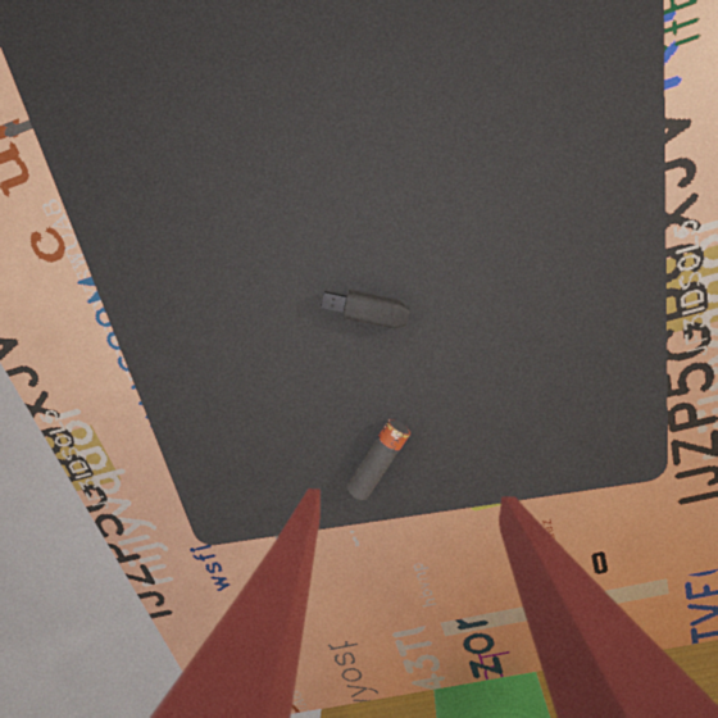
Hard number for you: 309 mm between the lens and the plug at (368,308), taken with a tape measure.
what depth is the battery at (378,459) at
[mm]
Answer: 343 mm.
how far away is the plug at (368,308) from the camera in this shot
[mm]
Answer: 309 mm.
